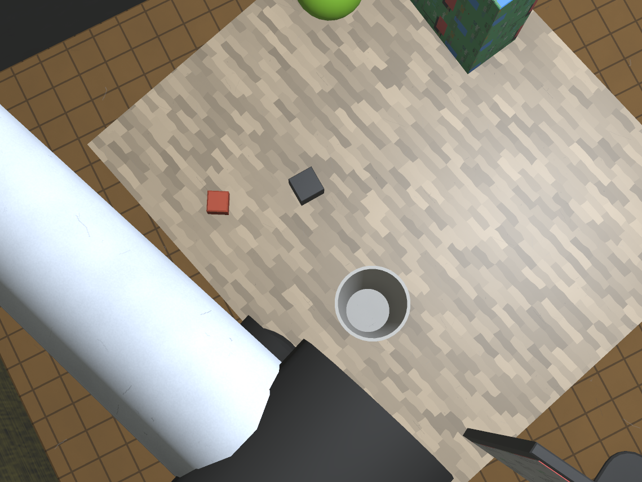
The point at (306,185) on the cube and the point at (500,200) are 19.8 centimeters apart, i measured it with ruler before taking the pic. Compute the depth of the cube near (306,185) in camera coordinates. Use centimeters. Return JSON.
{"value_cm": 116.2}
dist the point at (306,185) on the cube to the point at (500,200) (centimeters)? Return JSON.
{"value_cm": 19.8}
